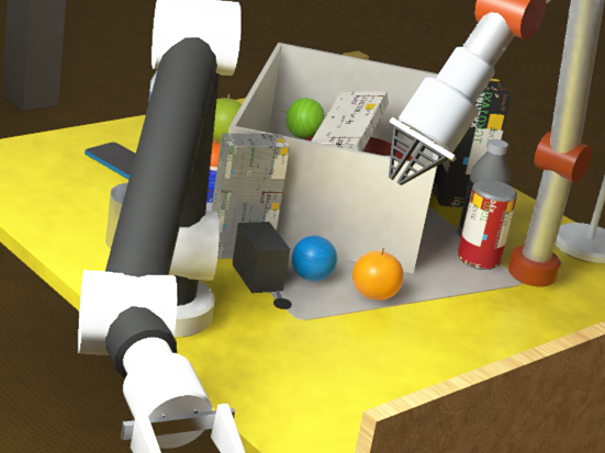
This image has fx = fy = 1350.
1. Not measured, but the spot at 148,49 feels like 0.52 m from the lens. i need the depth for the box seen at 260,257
1.84 m.
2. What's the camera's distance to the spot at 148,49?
4.92 m.
